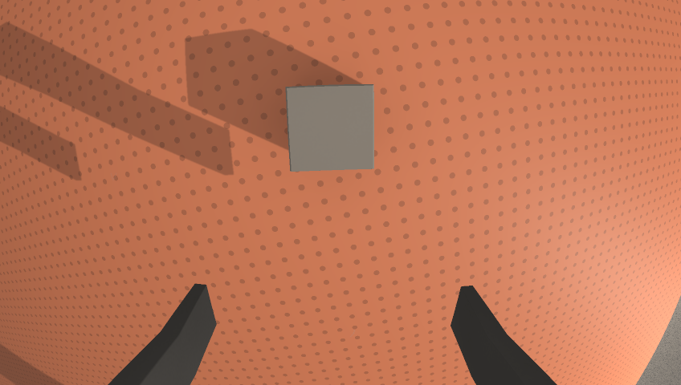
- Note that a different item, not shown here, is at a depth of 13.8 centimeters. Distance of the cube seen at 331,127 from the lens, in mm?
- 112mm
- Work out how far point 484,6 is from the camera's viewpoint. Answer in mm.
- 126mm
